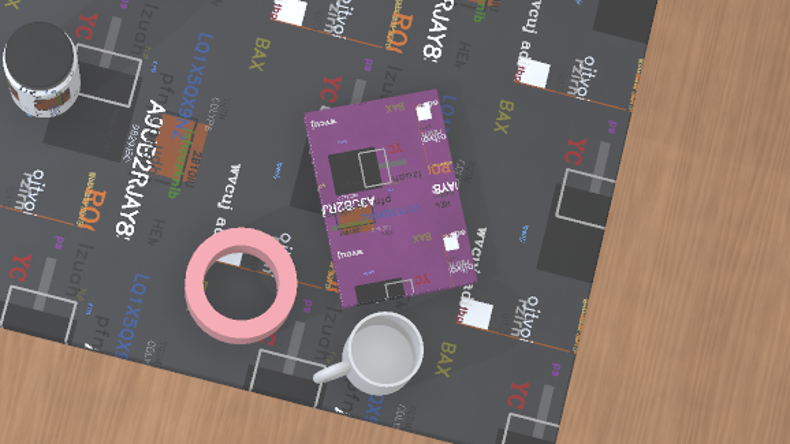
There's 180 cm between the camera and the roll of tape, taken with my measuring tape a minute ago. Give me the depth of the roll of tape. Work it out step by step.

Distance = 180.0 cm, as given
So the depth is 180.0 cm.
